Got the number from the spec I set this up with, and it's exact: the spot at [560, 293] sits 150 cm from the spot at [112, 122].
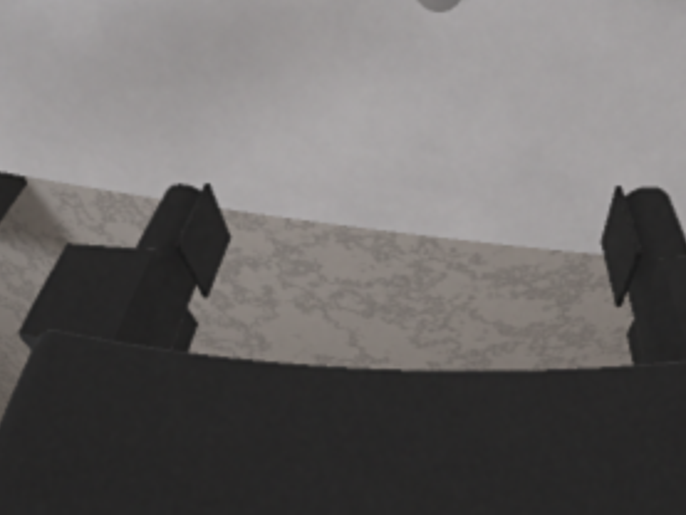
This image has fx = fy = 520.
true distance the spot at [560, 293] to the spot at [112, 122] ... 150 cm
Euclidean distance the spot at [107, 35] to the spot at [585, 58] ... 23.4 cm
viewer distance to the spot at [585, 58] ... 20.2 cm
